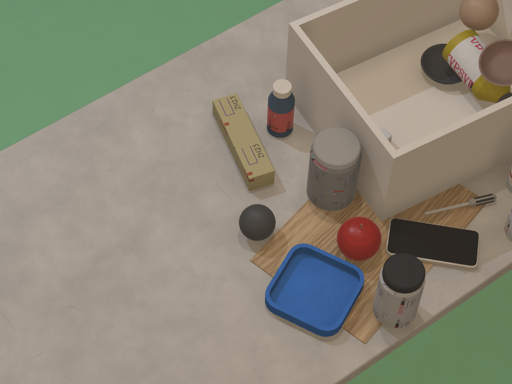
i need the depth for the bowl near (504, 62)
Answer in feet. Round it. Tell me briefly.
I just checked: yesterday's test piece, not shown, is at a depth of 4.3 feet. Looks like 6 feet.
